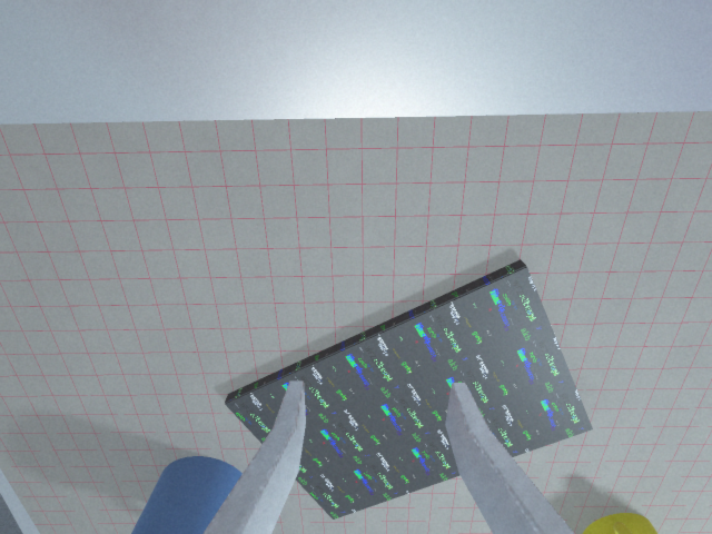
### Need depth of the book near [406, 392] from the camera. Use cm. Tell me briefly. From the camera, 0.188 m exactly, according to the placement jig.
Depth: 18.8 centimetres.

